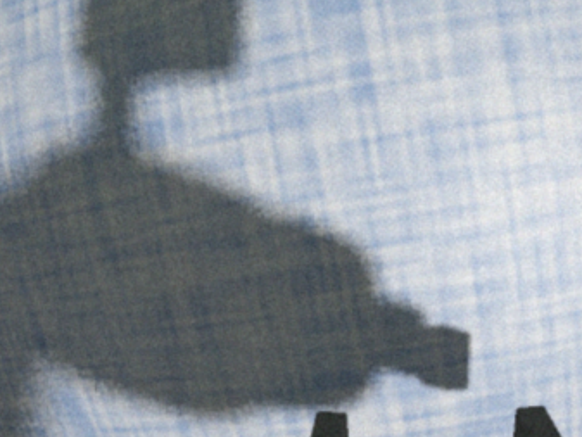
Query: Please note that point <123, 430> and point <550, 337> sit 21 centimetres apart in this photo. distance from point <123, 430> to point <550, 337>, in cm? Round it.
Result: 21
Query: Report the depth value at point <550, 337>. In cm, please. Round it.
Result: 20
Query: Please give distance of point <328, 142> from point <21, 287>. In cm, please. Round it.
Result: 17
